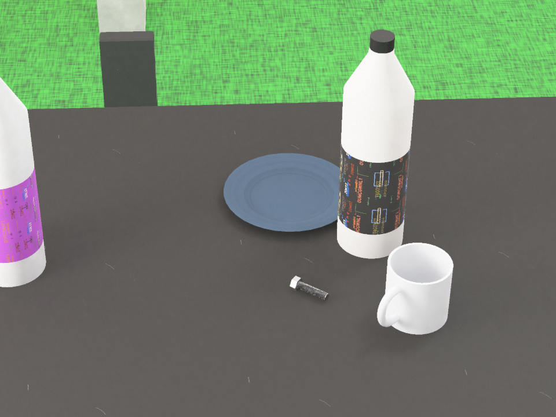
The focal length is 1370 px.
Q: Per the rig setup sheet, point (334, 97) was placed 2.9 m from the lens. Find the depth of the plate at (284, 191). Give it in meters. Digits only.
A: 1.54
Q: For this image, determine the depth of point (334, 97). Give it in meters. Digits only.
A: 2.9
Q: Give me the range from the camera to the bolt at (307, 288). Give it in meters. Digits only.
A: 1.4
